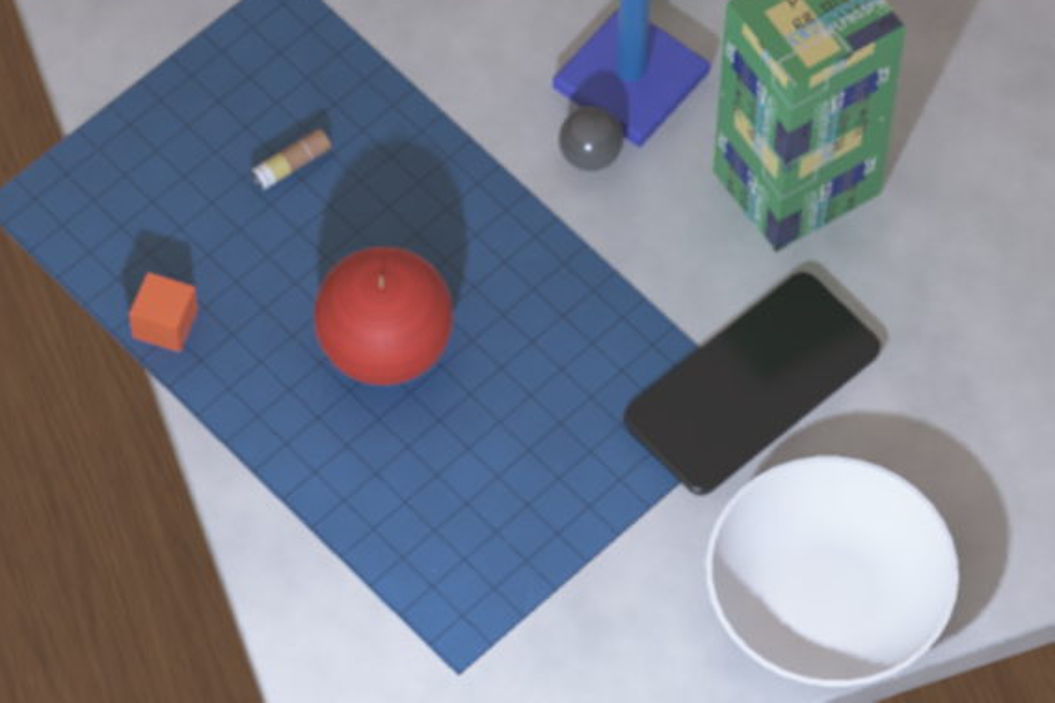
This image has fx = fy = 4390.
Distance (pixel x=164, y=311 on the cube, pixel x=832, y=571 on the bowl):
0.42 m
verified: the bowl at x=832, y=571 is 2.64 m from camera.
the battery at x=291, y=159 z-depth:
2.77 m
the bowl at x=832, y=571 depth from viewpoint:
2.64 m
